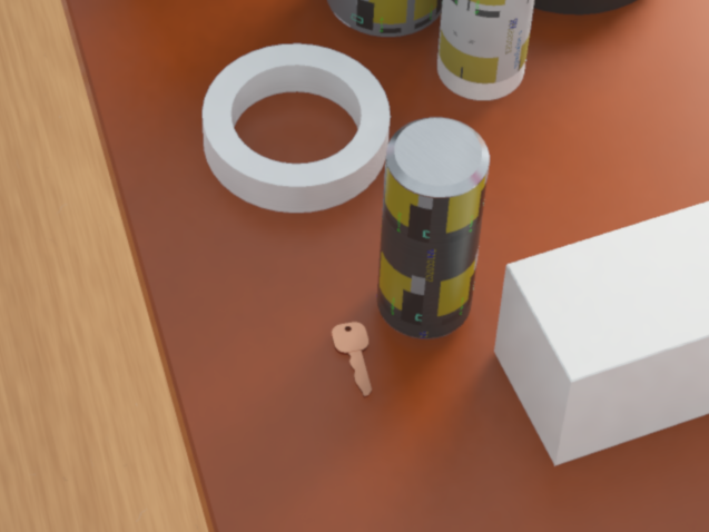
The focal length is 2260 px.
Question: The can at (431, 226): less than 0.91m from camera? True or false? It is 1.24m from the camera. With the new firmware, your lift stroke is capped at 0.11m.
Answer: false

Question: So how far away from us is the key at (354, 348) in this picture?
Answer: 1.32m

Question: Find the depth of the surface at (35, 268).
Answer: 2.57m

